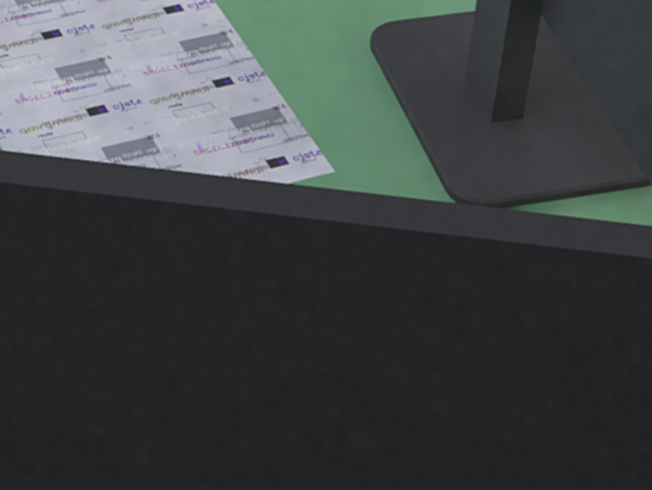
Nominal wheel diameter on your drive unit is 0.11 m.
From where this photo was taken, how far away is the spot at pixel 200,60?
The camera depth at the spot at pixel 200,60 is 1.47 m.
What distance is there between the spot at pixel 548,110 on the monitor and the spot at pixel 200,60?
Straight-line distance, the spot at pixel 548,110 on the monitor to the spot at pixel 200,60: 0.26 m.
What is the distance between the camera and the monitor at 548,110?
Seen from the camera, the monitor at 548,110 lies at a depth of 1.43 m.
